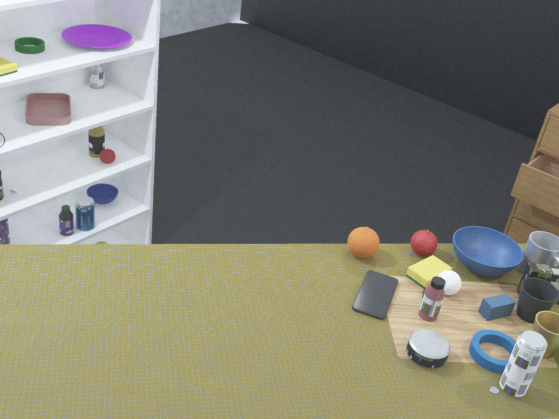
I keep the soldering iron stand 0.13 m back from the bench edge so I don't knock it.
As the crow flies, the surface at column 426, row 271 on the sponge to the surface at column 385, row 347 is 0.27 m.
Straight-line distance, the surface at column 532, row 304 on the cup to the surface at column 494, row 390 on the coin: 0.26 m.
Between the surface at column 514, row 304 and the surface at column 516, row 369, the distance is 0.26 m.
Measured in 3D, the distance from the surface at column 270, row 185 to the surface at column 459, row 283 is 2.1 m.
